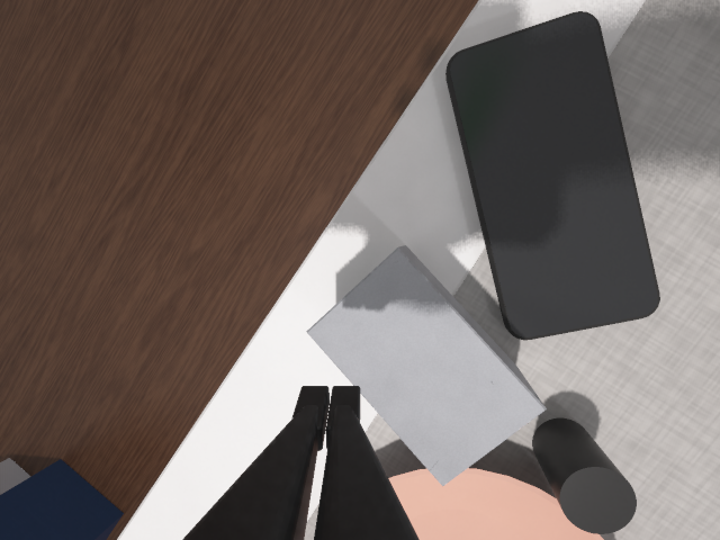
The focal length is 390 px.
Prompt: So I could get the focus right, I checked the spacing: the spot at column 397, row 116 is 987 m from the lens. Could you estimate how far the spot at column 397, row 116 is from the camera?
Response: About 987 mm, going by the photo. Is 987 m a typo?

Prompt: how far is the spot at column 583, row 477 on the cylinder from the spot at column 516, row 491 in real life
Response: 42 mm.

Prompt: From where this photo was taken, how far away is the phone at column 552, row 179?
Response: 199 mm.

